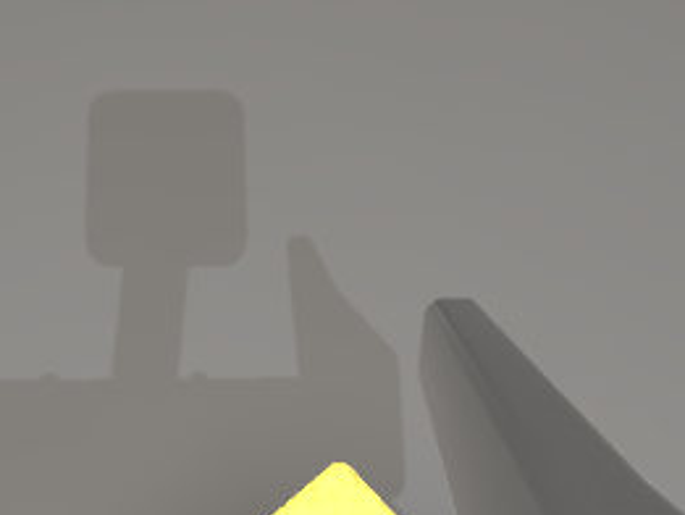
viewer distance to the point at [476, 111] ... 36.5 centimetres
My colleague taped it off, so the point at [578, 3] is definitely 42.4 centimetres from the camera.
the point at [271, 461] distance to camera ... 32.8 centimetres
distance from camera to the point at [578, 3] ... 42.4 centimetres
